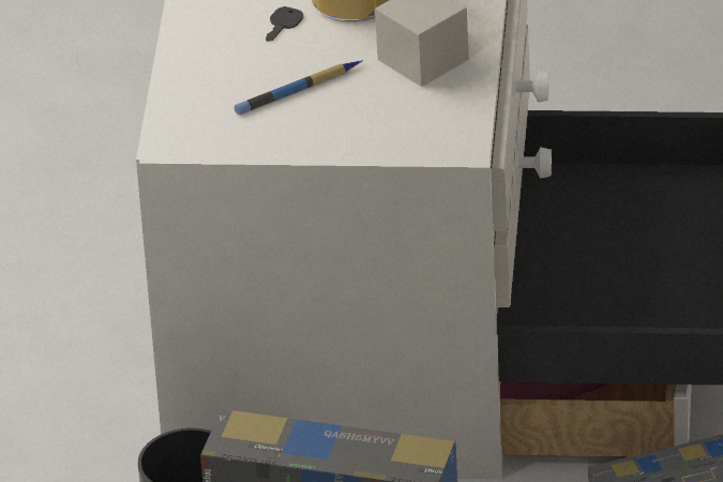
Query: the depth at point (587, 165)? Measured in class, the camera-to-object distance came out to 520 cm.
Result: The depth of point (587, 165) is 520 cm.
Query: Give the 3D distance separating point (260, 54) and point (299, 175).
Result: The distance from point (260, 54) to point (299, 175) is 17 cm.
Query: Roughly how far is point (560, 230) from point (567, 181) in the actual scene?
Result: The distance from point (560, 230) to point (567, 181) is 8 cm.
